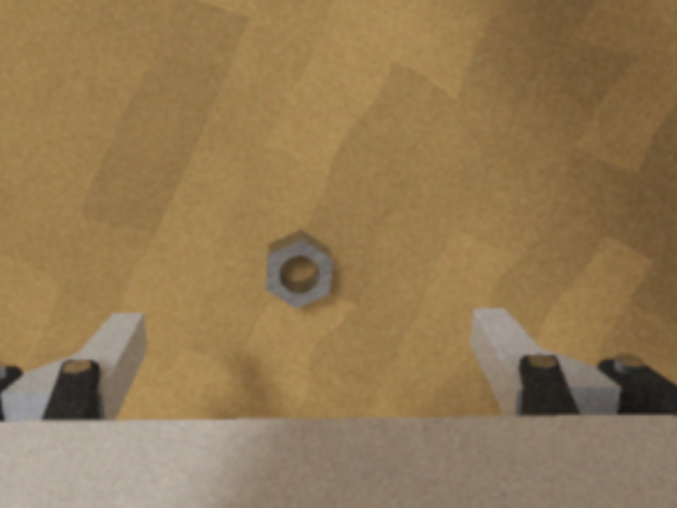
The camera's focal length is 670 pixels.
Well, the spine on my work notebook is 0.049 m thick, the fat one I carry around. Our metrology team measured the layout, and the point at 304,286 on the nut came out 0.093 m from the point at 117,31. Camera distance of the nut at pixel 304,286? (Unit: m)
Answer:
0.207 m.
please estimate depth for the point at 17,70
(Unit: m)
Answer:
The depth is 0.181 m.
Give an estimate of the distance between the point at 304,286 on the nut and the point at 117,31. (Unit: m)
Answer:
It comes to 0.093 m.
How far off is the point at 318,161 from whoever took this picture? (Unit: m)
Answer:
It's 0.199 m away.
